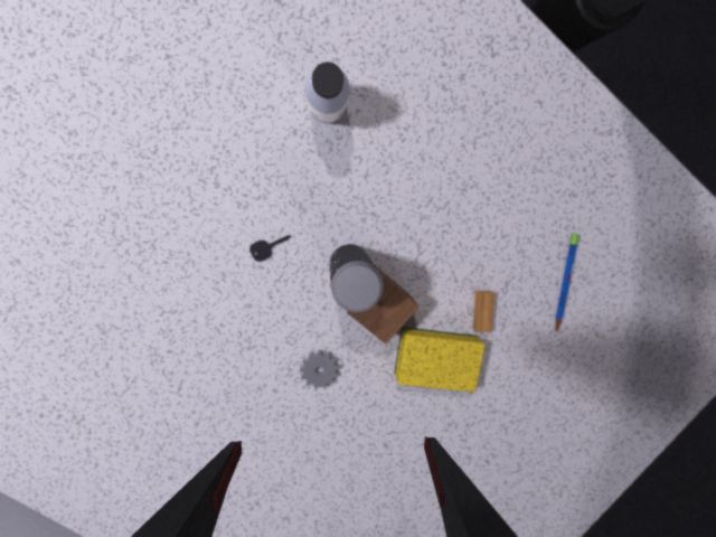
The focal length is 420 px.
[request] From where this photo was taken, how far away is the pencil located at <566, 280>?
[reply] ~22.6 inches
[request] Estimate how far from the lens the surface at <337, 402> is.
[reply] ~23.2 inches
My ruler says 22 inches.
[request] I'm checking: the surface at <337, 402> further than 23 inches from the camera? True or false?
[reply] false
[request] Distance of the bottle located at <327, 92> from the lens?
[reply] ~14.7 inches
